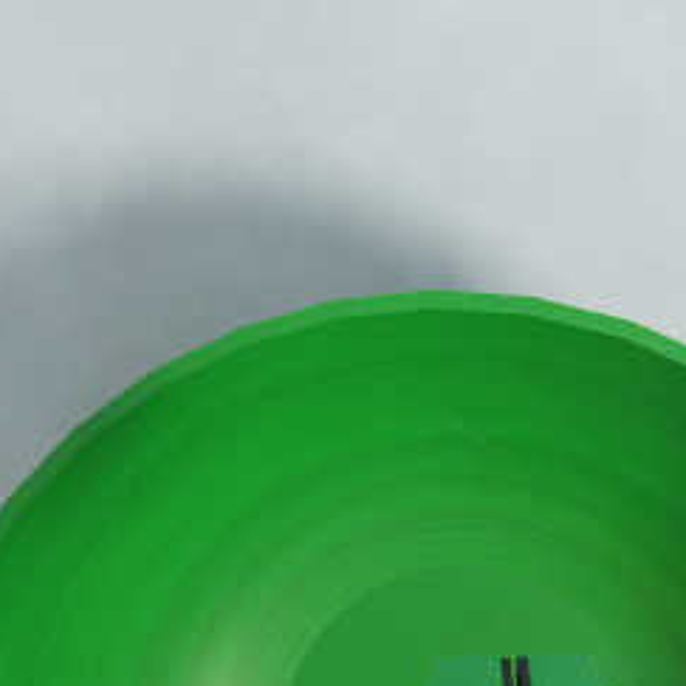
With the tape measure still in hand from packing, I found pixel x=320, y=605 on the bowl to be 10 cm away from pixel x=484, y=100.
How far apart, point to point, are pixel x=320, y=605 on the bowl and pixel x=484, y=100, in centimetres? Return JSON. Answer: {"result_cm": 10}
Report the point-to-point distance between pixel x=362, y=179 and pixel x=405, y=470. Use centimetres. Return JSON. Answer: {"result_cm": 5.6}
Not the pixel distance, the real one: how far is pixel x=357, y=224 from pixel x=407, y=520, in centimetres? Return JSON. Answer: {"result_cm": 5.7}
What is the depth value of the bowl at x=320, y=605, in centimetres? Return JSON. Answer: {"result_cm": 25.8}
